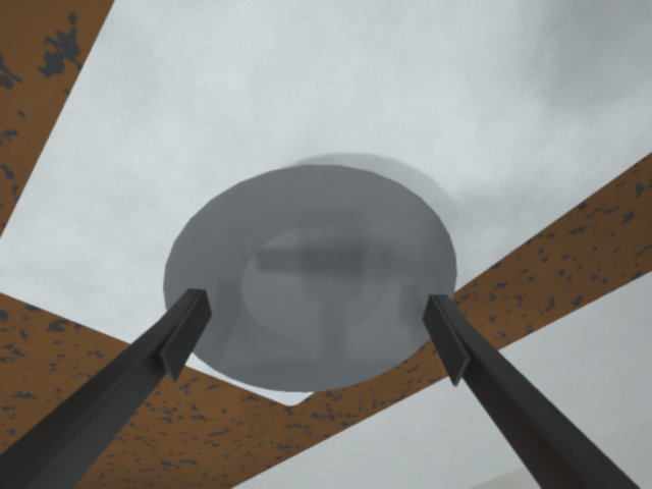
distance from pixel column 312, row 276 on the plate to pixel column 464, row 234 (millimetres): 90
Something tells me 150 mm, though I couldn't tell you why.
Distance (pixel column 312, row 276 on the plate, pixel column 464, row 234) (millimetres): 90
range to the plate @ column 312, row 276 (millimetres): 139
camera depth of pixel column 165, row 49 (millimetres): 88
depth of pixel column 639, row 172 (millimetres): 134
